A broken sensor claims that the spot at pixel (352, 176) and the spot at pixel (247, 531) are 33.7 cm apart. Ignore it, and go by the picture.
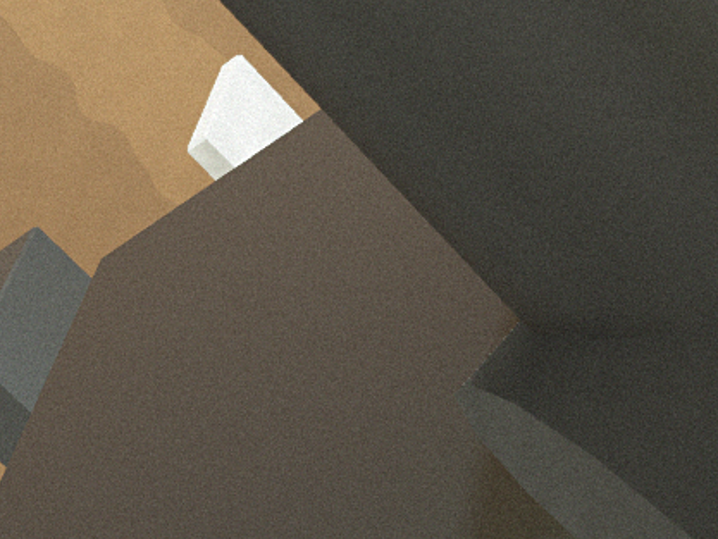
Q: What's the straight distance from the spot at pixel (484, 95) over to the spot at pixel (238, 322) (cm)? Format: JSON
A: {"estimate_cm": 69.8}
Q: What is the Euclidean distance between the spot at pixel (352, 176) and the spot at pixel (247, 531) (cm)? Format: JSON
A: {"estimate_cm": 27.8}
